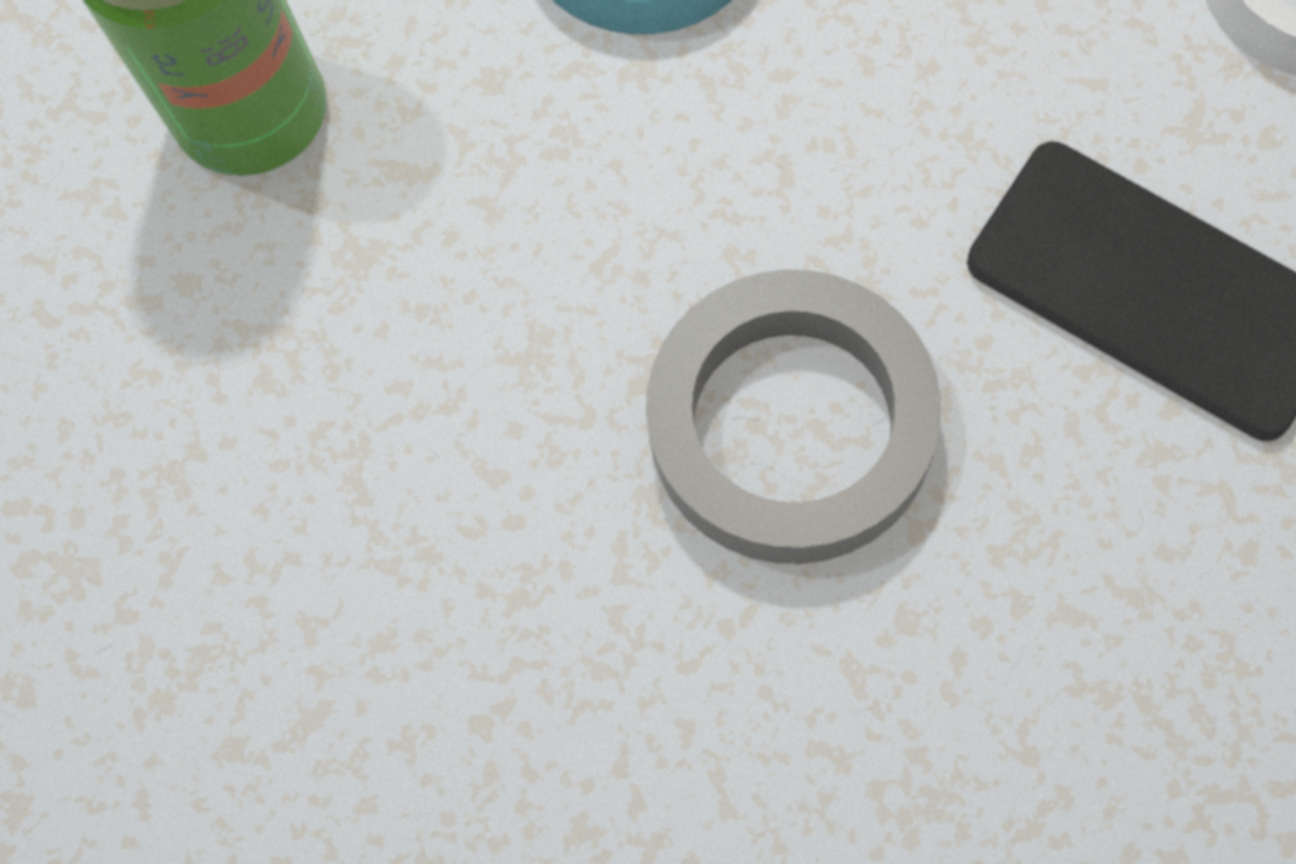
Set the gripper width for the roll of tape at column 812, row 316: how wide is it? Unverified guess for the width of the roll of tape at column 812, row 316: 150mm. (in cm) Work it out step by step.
Distance from the camera ≈ 61.3 cm
Opposite edges: (646, 416), (940, 416)
Span in pixels = 940 − 646 = 294 px
Focal length ≈ 1650 px
Real span = distance from the camera × span in pixels ÷ focal length = 61.3 × 294 ÷ 1650 = 10.9 cm
